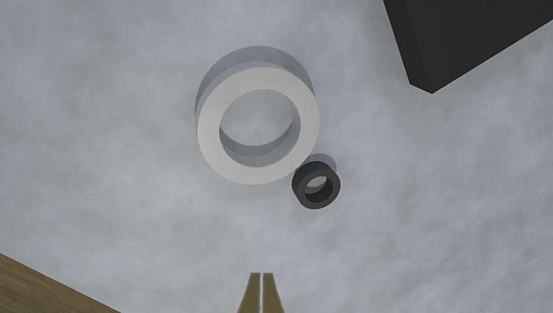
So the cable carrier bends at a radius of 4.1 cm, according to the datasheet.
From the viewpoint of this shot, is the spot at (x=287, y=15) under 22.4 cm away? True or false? False.
